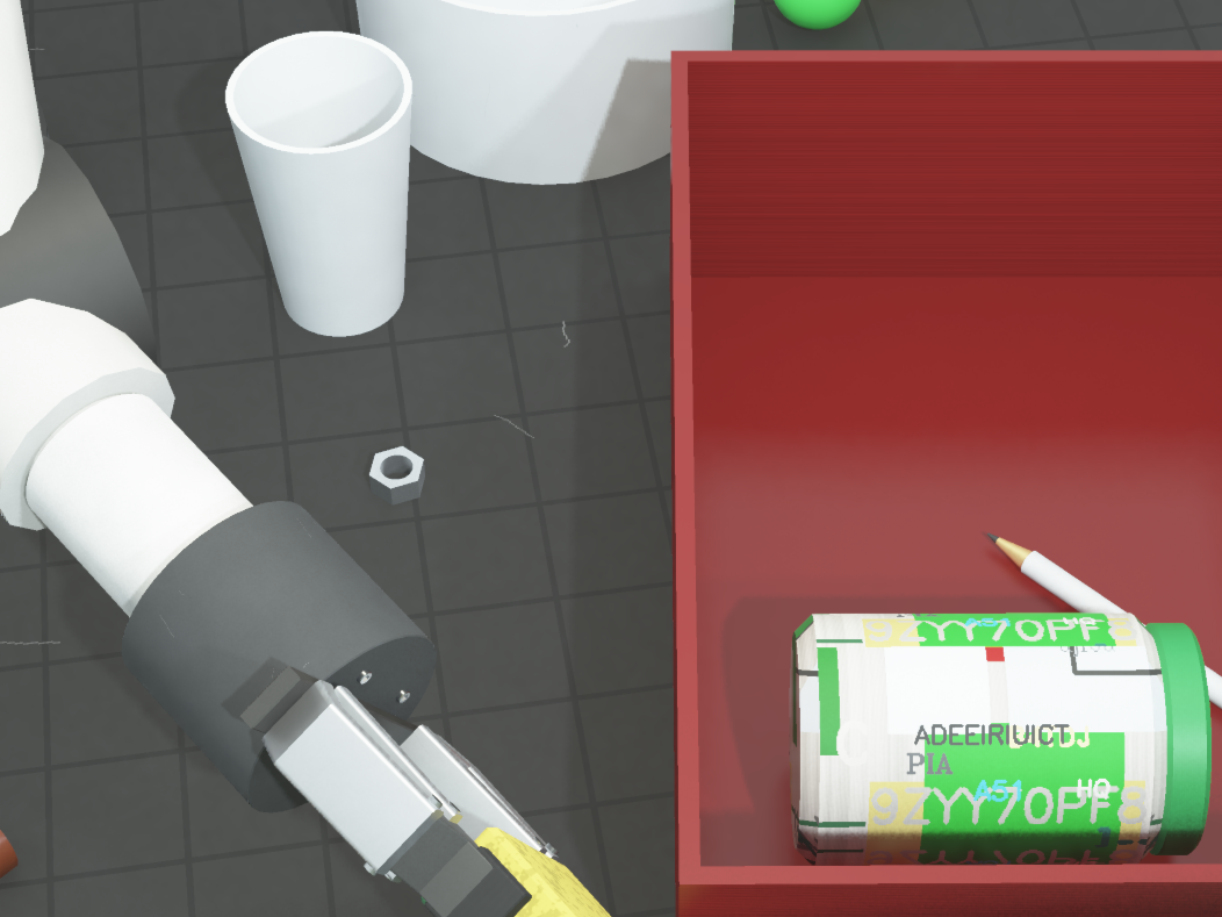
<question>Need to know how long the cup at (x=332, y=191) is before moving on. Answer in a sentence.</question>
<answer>Along its longest axis, the cup at (x=332, y=191) measures 0.123m.</answer>
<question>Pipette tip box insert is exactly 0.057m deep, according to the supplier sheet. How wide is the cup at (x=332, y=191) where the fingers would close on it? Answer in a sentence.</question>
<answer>Measured across, the cup at (x=332, y=191) comes to 0.062m.</answer>
